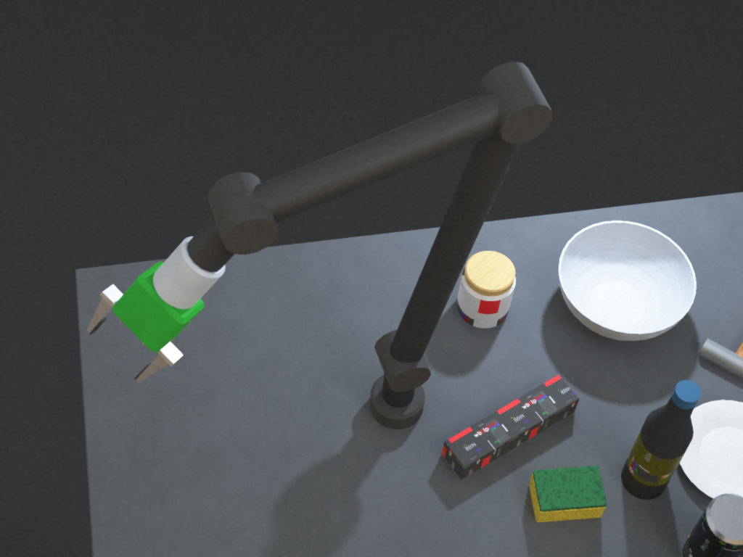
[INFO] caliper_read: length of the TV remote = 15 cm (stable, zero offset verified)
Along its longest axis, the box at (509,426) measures 20 cm.
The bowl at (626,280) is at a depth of 185 cm.
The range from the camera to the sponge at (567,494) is 161 cm.
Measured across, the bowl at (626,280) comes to 19 cm.
